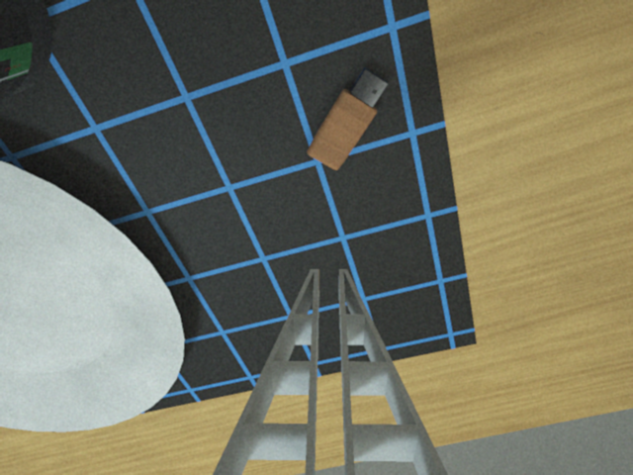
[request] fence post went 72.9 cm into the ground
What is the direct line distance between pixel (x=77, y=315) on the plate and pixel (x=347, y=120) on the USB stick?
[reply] 20.3 cm
